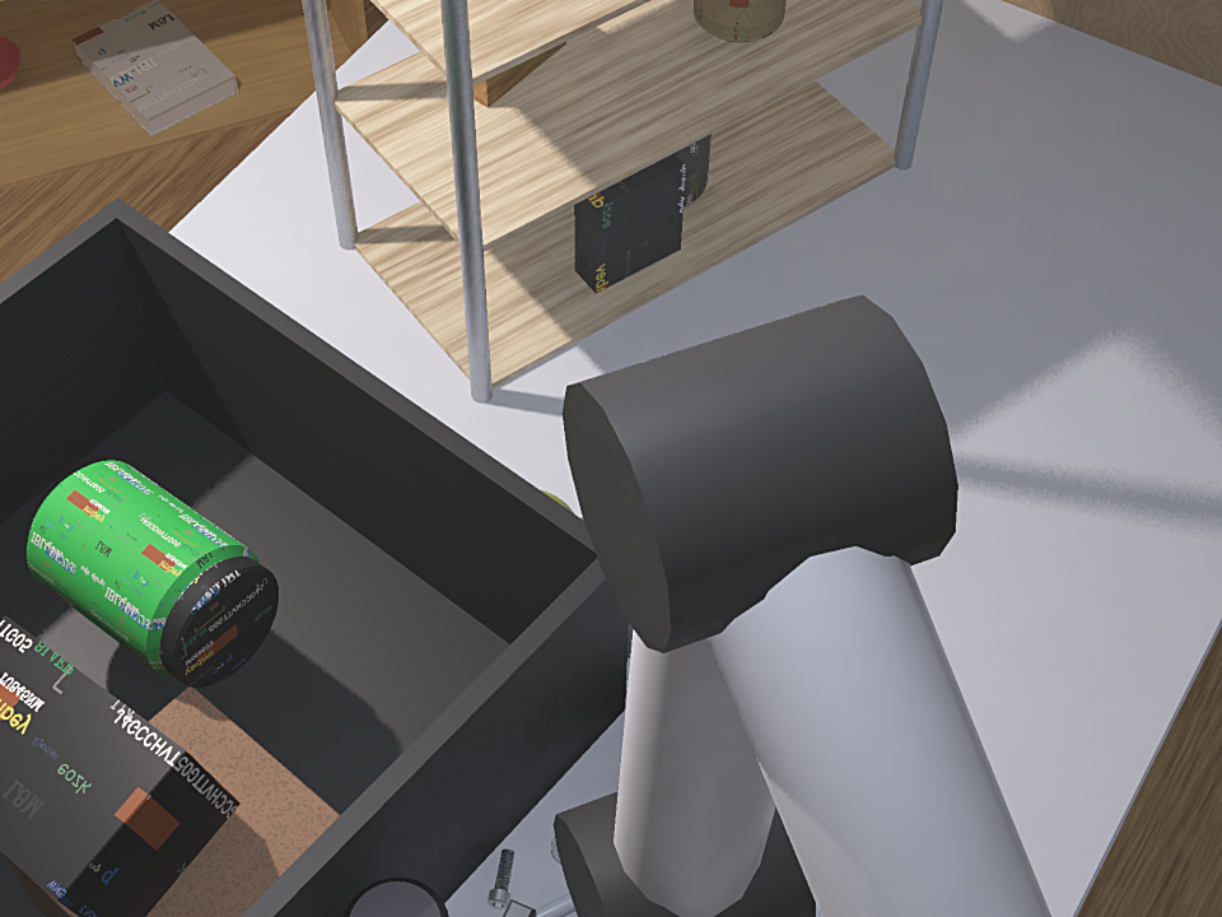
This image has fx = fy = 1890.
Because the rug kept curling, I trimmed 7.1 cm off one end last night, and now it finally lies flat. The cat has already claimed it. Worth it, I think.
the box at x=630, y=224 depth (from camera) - 128.6 cm
